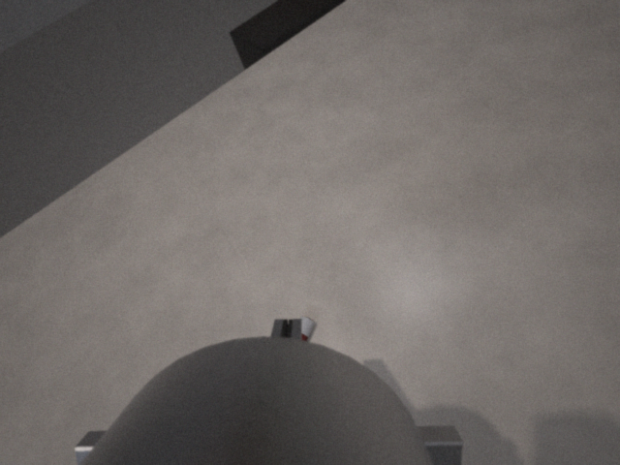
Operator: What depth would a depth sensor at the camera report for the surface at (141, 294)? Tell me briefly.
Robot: Its depth is about 0.339 meters.
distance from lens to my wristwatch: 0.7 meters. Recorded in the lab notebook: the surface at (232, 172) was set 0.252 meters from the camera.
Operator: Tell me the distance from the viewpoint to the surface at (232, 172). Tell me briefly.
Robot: From what you told me, 0.252 meters.
